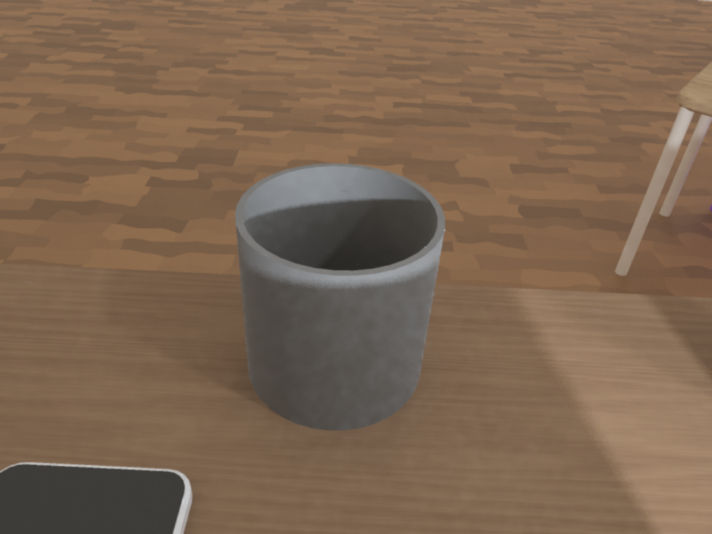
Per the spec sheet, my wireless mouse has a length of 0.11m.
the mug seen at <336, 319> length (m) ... 0.12
